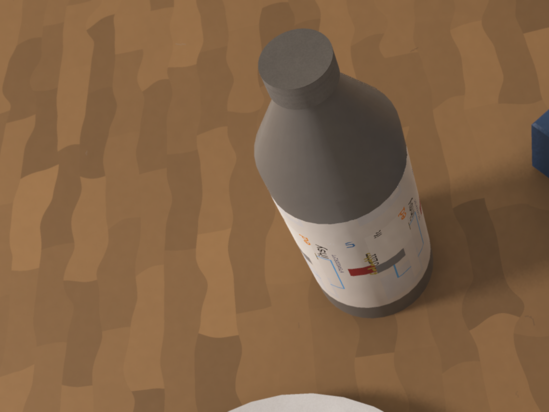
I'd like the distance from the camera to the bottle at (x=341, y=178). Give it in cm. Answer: 34.3 centimeters
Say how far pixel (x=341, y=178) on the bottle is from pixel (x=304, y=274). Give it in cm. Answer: 14.6 centimeters
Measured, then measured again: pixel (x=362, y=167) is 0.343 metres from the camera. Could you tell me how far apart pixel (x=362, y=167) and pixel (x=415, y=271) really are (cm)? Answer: 10.7 centimeters
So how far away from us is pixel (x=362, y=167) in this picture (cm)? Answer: 34.3 centimeters
